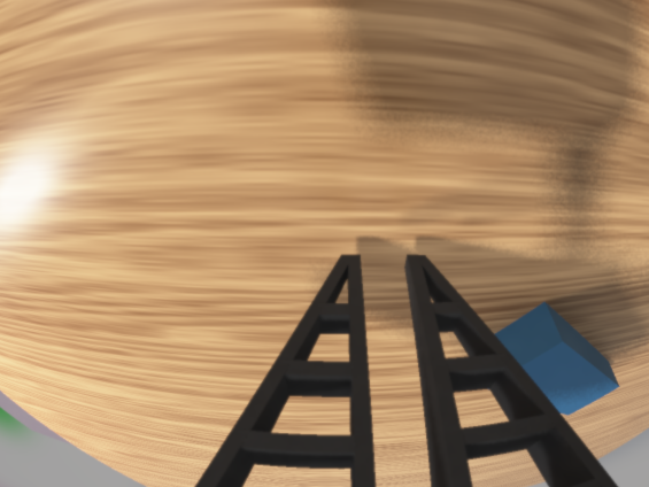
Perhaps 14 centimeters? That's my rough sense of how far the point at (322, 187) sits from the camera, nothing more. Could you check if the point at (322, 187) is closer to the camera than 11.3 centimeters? yes
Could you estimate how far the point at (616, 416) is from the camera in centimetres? 28.3 centimeters, roughly.
